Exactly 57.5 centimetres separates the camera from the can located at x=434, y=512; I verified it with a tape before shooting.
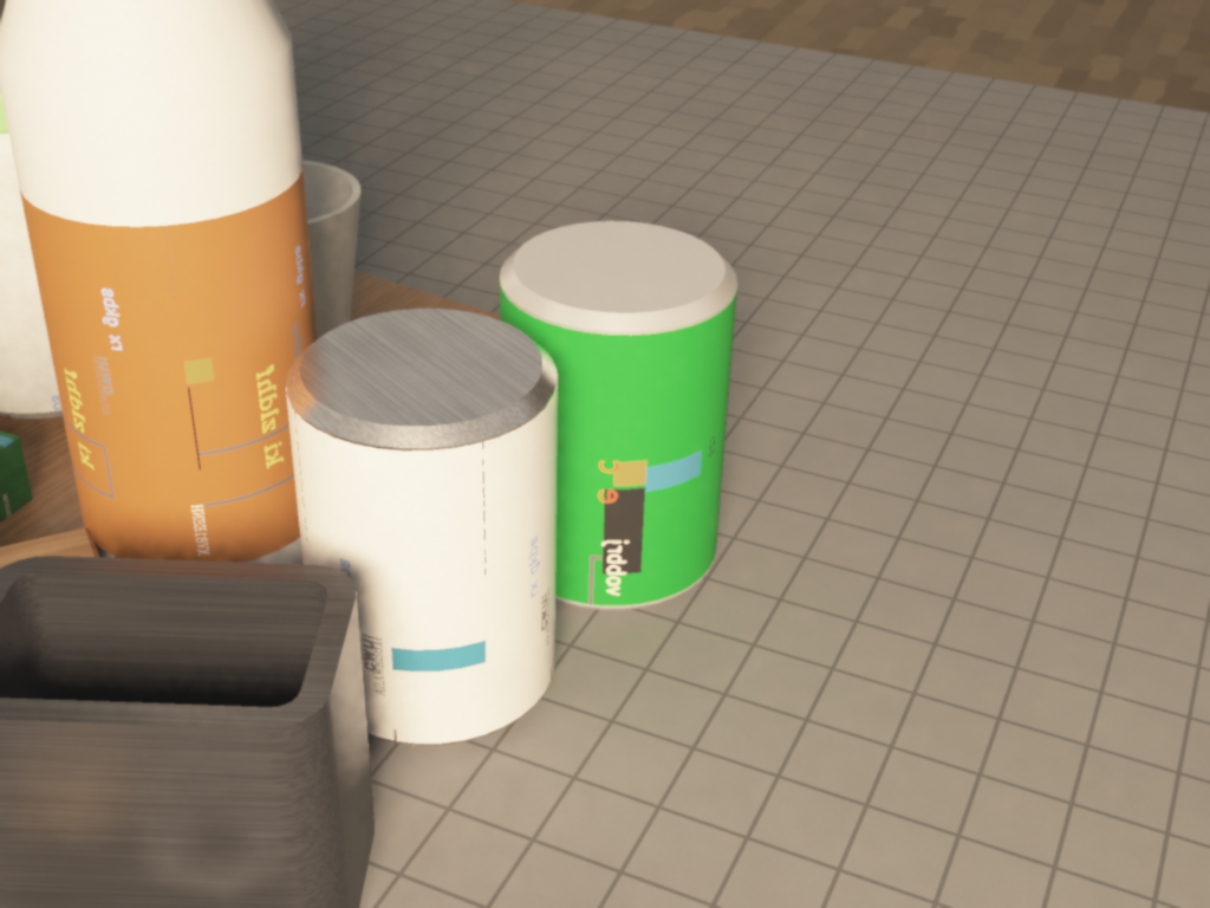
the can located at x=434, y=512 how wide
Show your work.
Depth = 57.5 cm (from the question)
Edge pixels: (300, 527), (555, 527)
Apparent size = 555 - 300 = 255 px
Focal length ≈ 1520 px
Actual size = depth * apparent size / focal length = 57.5 * 255 / 1520 = 9.6 cm
